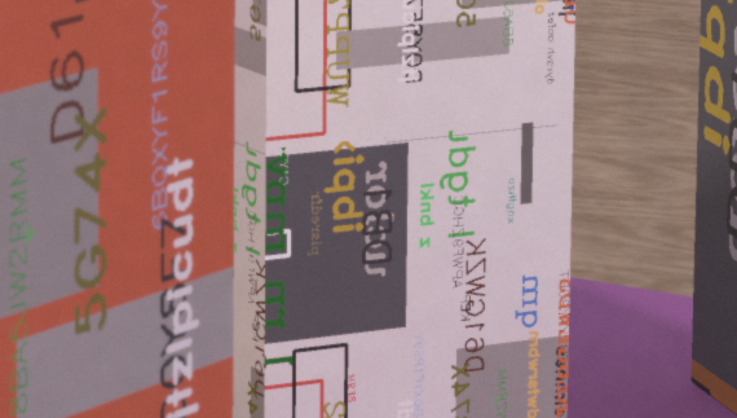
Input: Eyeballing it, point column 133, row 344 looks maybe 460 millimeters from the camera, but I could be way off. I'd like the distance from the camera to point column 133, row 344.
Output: It's 524 millimeters away.
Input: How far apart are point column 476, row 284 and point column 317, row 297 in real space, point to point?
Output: roughly 30 millimeters
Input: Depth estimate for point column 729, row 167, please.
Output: The camera is 968 millimeters from point column 729, row 167.
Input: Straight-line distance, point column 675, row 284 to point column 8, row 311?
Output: I'd say 2813 millimeters.
